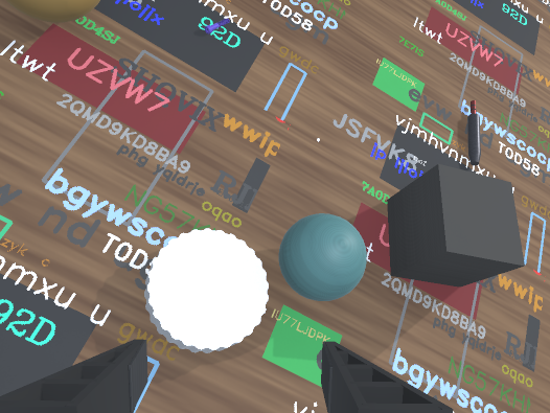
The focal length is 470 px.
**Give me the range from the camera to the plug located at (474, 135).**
32.3 centimeters.

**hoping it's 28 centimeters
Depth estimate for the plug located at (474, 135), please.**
32.3 centimeters.

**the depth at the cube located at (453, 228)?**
23 centimeters.

